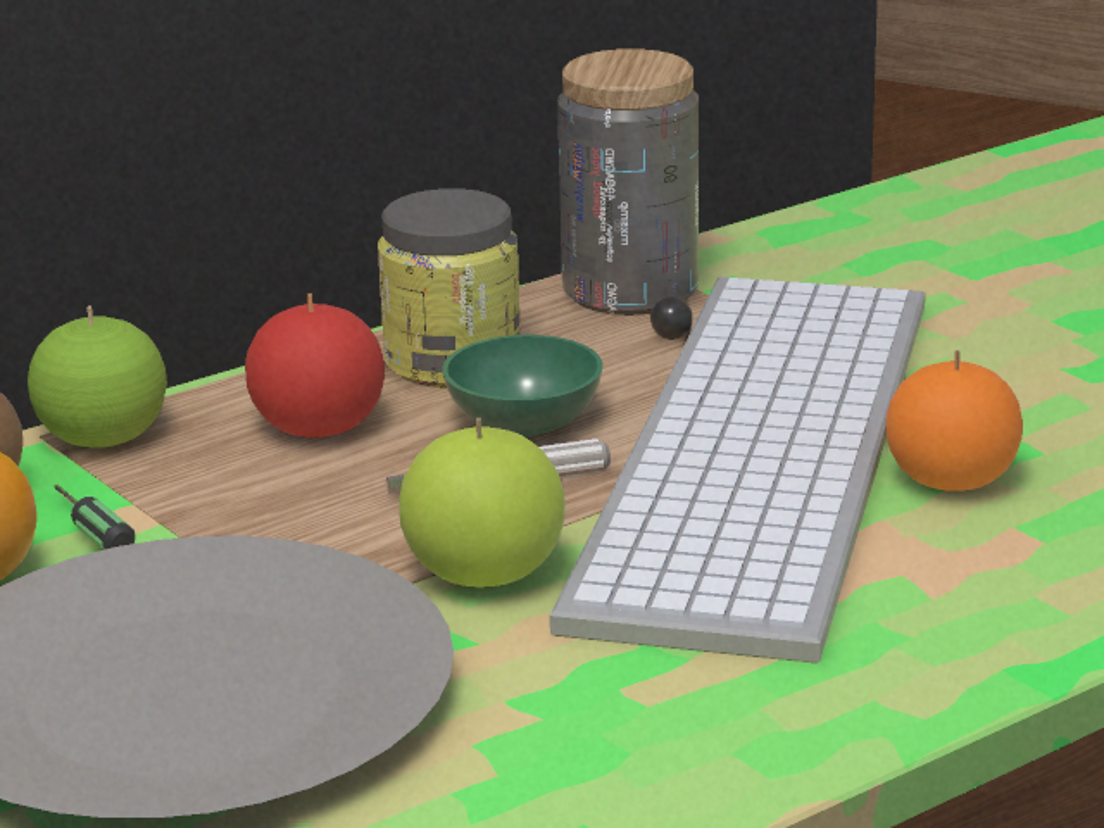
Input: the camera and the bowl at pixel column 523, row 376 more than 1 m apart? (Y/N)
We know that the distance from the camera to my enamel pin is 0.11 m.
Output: Y
